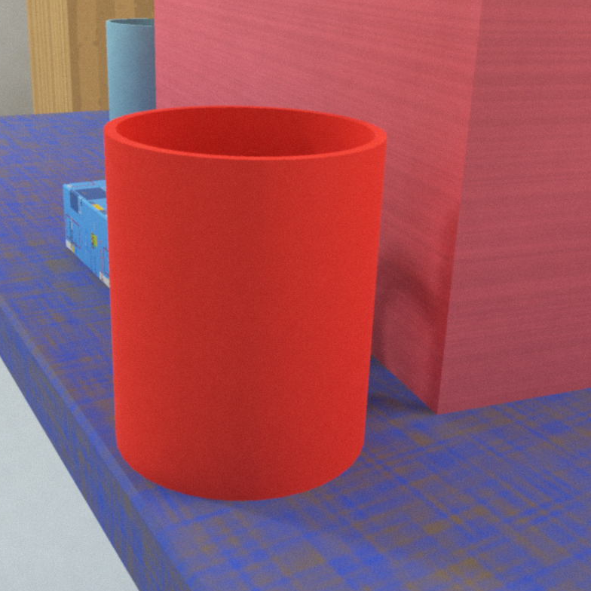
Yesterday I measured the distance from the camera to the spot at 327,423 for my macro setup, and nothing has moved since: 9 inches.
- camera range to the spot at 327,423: 9 inches
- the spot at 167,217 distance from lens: 8 inches
